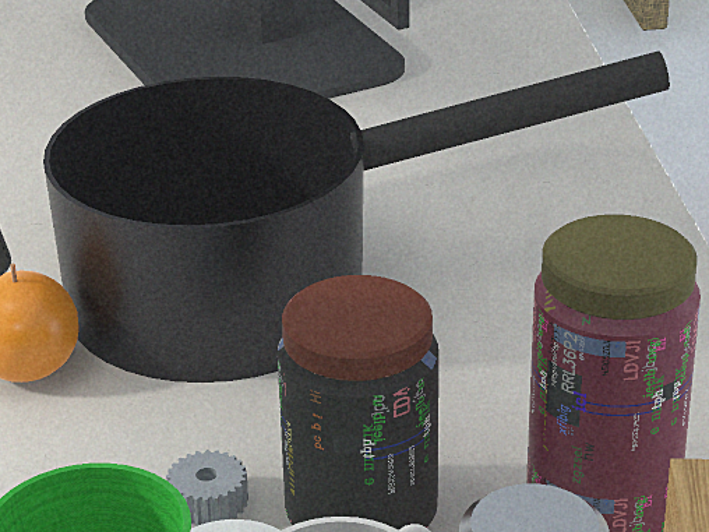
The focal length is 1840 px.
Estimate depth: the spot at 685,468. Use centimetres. 70 cm
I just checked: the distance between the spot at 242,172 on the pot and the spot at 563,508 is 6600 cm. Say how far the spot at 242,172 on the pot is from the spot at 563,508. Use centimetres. Roughly 46 cm. The 6600 cm figure must have the wrong number or unit.
